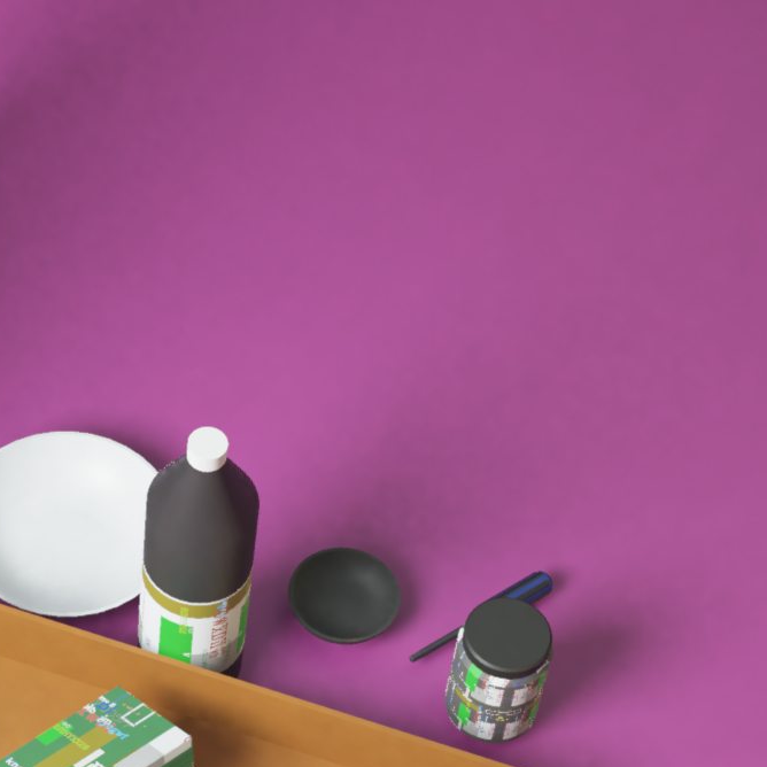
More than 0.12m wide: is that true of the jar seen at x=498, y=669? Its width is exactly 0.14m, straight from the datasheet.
Yes.
